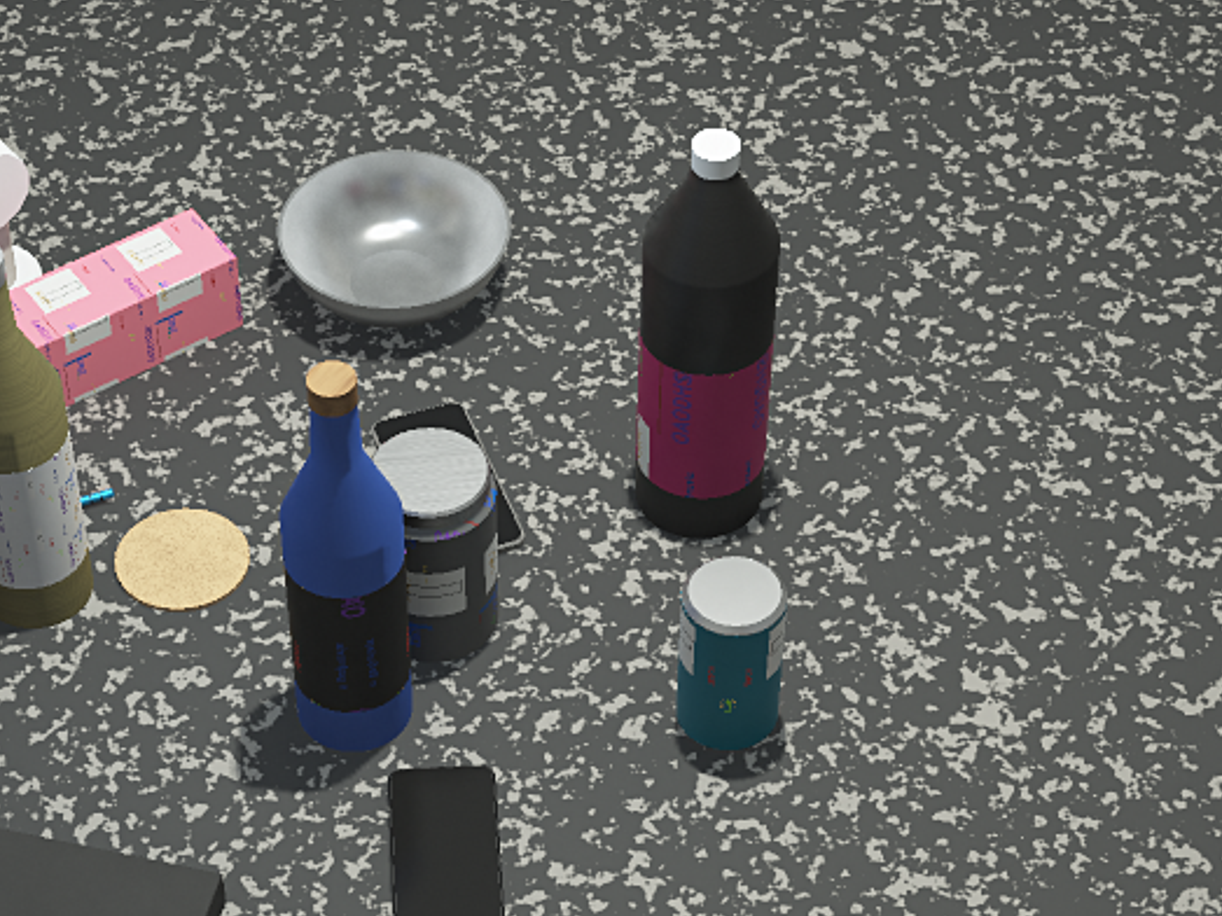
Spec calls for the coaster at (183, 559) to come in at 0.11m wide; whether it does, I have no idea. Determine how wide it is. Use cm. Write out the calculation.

Depth ≈ 224.4 cm
Edge pixels: (115, 560), (248, 560)
Size in the image = 248 - 115 = 133 px
Focal length ≈ 3280 px
Real size = depth · size in the image / focal length = 224.4 · 133 / 3280 = 9.1 cm
